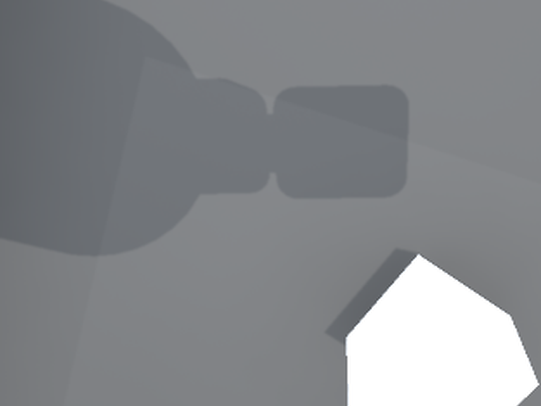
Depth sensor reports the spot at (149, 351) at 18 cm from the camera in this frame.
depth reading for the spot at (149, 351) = 18 cm
